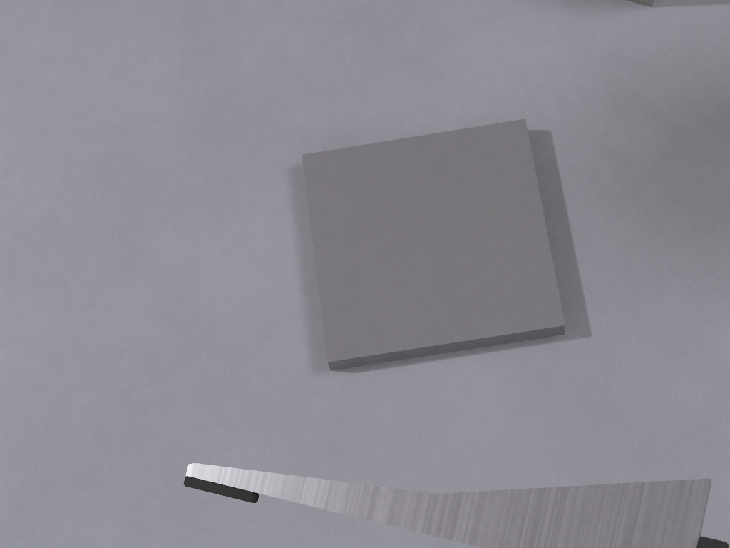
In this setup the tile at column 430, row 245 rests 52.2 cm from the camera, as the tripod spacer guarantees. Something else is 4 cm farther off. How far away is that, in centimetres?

56.2 cm

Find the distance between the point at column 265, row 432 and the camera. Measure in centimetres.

51 cm

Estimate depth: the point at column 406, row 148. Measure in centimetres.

53.7 cm

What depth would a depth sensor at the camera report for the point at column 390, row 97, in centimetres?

55.5 cm

